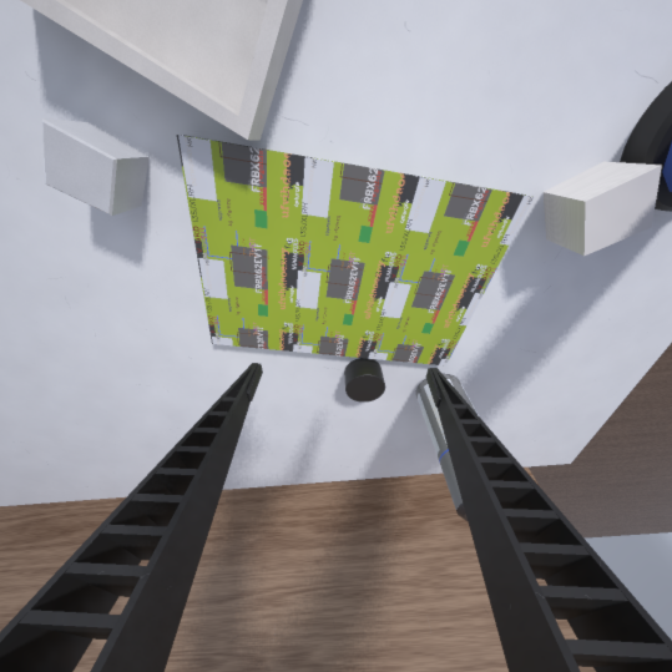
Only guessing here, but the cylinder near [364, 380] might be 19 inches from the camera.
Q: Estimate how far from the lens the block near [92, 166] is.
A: 5.9 inches
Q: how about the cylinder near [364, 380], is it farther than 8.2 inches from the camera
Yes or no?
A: yes
